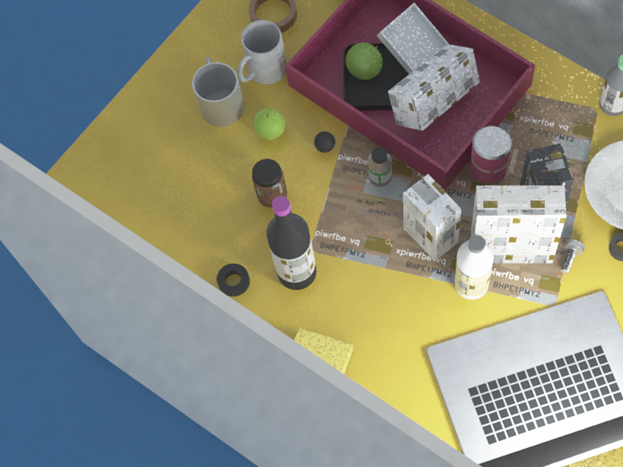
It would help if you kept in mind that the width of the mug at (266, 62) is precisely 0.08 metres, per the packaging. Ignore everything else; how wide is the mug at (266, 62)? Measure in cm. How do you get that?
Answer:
Physical size = 8.0 cm (as stated)
Answer: 8.0 cm
